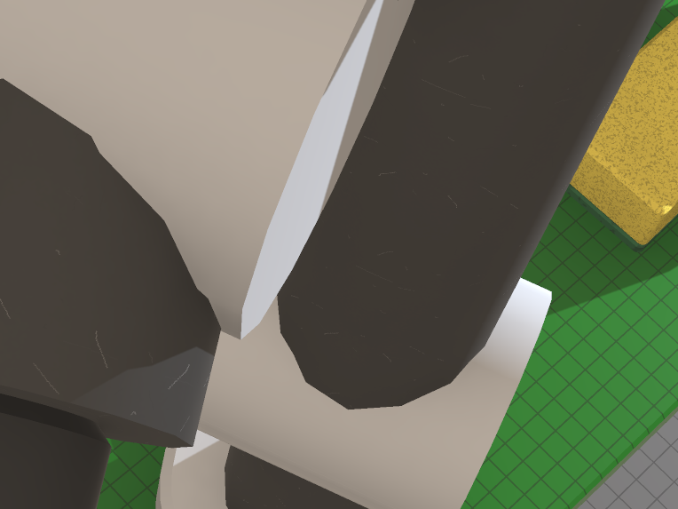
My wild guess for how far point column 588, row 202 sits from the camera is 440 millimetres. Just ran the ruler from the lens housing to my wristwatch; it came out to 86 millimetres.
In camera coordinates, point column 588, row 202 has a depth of 758 millimetres.
